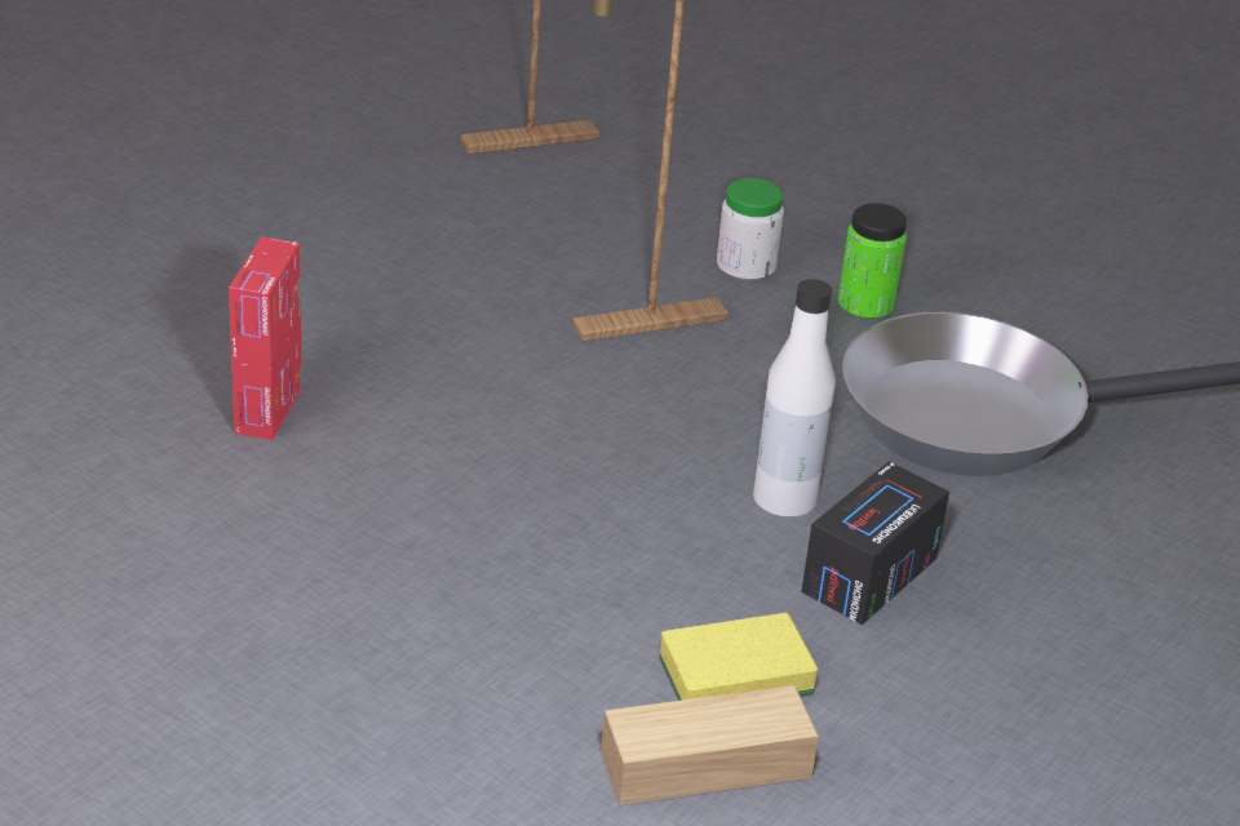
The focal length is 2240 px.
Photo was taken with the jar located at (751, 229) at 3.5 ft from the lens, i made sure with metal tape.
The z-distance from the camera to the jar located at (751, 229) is 3.5 ft.
